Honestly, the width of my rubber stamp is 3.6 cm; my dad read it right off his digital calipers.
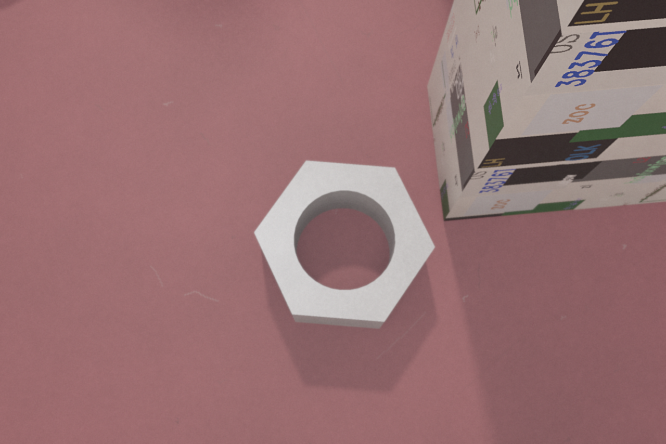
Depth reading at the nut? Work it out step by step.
Real size ≈ 3.8 cm
Edges: (278, 199), (407, 287)
Size in the image = √((407 − 278)² + (287 − 199)²) = 156 px
Focal length ≈ 880 px
Distance from the camera = focal length × real size ÷ size in the image = 880 × 3.8 ÷ 156 = 21.4 cm
